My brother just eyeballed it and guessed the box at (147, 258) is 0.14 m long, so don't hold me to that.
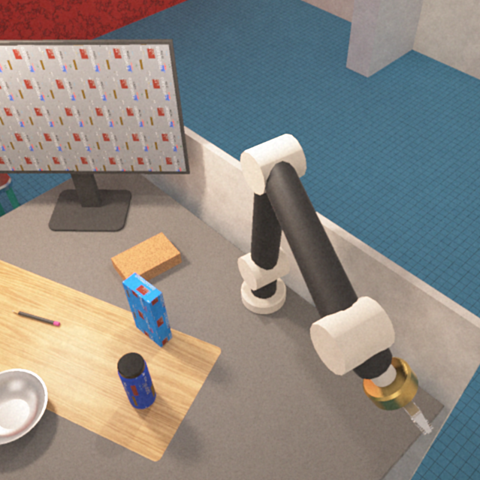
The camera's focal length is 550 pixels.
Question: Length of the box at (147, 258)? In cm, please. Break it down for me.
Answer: Depth ≈ 143.5 cm
Endpoints: (120, 274), (174, 246)
Size in the image = √((174 - 120)² + (274 - 246)²) = 61 px
Actual size = depth · size in the image / focal length = 143.5 · 61 / 550 = 15.9 cm
